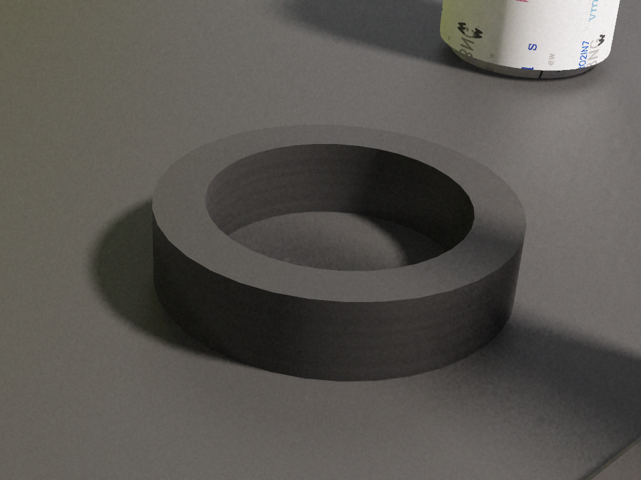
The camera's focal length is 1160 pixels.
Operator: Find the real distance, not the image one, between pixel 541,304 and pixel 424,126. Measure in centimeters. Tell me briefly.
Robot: I'd say 12.4 cm.
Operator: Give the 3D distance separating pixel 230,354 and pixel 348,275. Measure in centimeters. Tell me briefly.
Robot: About 3.7 cm apart.
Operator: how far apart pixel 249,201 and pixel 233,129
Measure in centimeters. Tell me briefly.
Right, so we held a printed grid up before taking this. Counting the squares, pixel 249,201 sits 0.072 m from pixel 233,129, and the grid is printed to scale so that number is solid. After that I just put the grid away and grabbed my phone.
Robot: 7.2 cm
